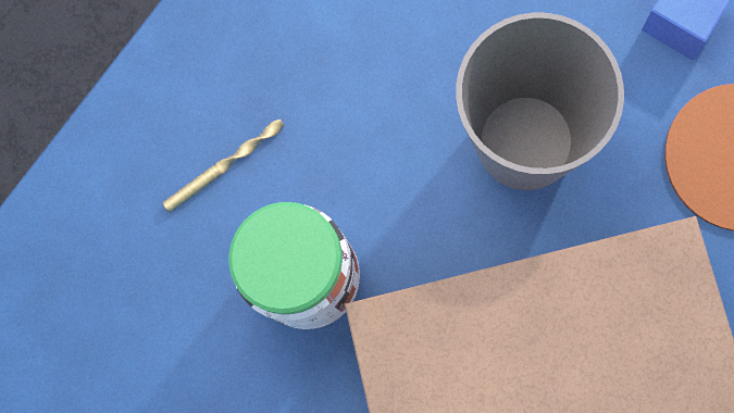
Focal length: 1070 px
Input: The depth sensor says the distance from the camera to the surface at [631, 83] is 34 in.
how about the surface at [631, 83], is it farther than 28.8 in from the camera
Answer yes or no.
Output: Yes
